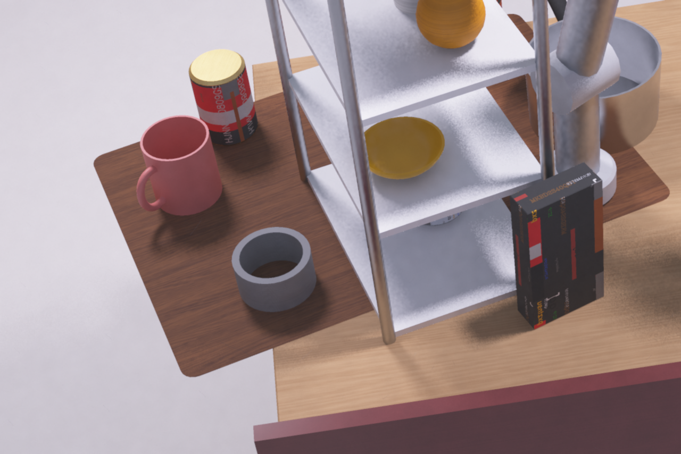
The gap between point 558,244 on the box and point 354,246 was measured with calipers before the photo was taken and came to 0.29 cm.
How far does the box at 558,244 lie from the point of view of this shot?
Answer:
Its depth is about 1.66 meters.
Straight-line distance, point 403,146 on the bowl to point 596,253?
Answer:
roughly 0.24 meters
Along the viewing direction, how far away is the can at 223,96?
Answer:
I'd say 1.97 meters.
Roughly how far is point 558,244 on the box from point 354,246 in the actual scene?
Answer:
0.29 cm can't be right. It looks like about 0.29 meters.
